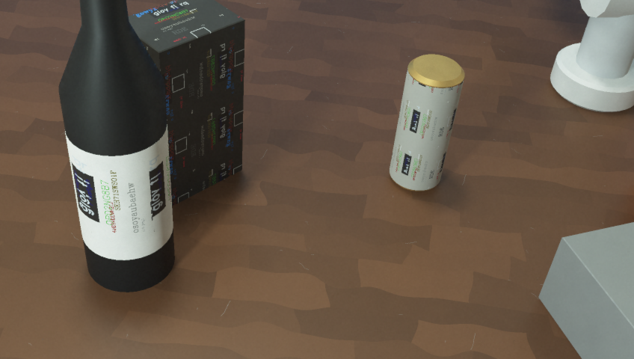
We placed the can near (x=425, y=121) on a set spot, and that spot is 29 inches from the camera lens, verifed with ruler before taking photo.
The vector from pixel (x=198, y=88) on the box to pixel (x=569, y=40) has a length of 22.7 inches.
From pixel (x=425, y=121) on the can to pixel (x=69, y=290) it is 13.7 inches.
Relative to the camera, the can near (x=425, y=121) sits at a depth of 29 inches.
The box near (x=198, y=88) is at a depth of 27.3 inches.
